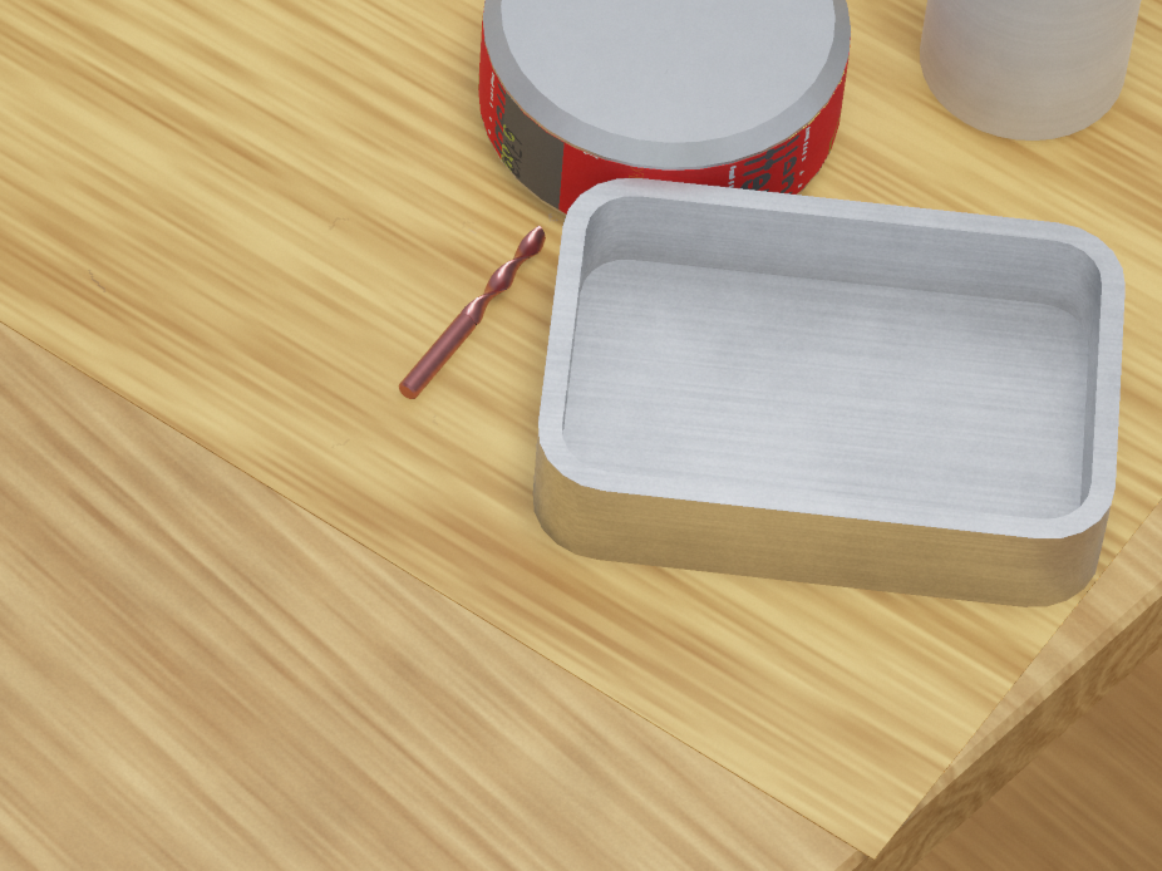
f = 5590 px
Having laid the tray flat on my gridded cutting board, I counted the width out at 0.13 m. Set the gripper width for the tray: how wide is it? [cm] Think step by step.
Physical size = 13.0 cm (given)
So the width is 13.0 cm.
